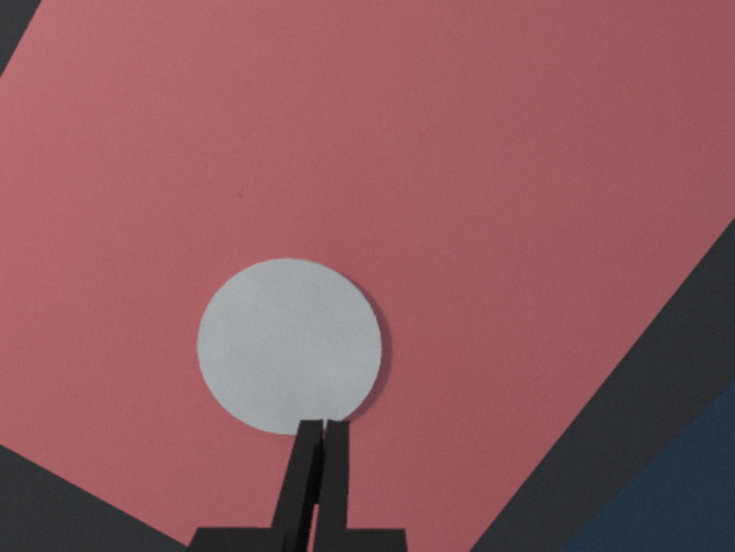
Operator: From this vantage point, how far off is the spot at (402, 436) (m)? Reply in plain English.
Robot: Maybe 0.254 m.
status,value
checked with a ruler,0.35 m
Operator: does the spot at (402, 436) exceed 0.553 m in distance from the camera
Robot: Nope
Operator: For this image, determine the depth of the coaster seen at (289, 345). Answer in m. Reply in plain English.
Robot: The camera is 0.329 m from the coaster seen at (289, 345).
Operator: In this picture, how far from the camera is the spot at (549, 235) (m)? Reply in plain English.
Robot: 0.327 m from the camera.
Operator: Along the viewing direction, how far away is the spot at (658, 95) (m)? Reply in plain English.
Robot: 0.313 m from the camera.
